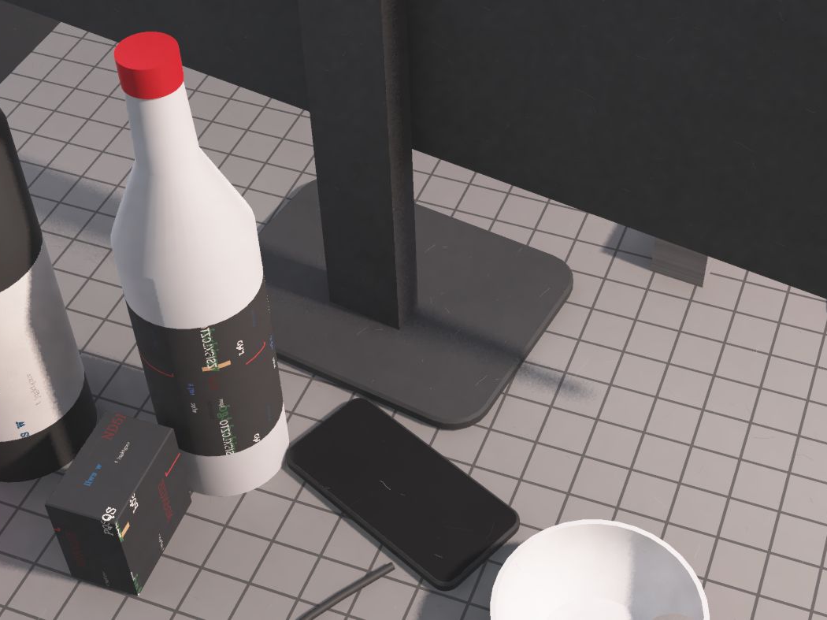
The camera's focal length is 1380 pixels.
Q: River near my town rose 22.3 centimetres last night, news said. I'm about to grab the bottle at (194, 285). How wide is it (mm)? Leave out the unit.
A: 74
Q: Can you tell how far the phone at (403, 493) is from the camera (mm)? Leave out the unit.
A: 830
